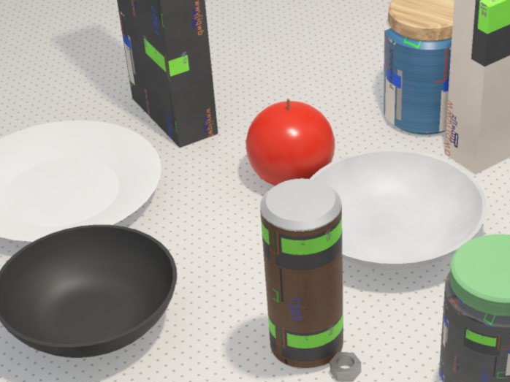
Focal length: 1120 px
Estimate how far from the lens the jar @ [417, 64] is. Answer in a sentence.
The distance between the lens and the jar @ [417, 64] is 961 mm.
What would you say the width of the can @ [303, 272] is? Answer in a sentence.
The can @ [303, 272] has a width of 51 mm.
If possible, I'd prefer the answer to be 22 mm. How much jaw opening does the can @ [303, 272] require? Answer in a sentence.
Edge to edge, the can @ [303, 272] spans 51 mm.
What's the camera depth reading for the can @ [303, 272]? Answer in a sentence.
The depth at the can @ [303, 272] is 733 mm.
